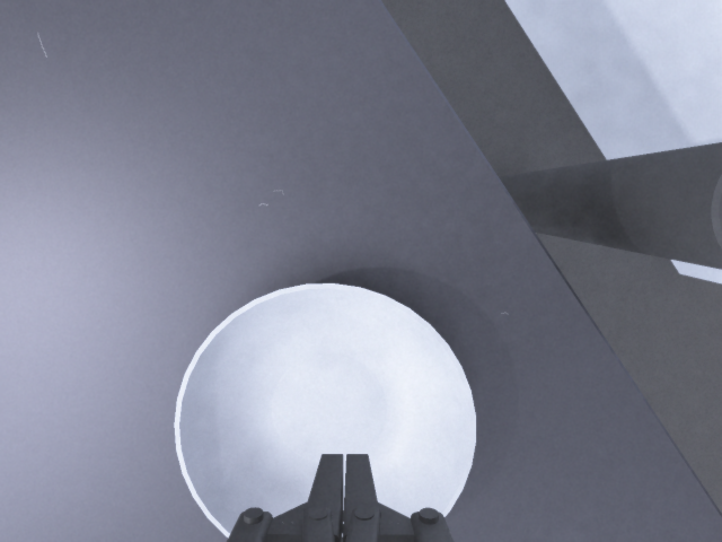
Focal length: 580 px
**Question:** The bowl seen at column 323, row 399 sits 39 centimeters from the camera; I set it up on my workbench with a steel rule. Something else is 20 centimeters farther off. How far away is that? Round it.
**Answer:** 59 centimeters

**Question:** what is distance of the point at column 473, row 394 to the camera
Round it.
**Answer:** 39 centimeters

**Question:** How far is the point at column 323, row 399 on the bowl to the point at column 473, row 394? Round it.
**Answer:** 10 centimeters

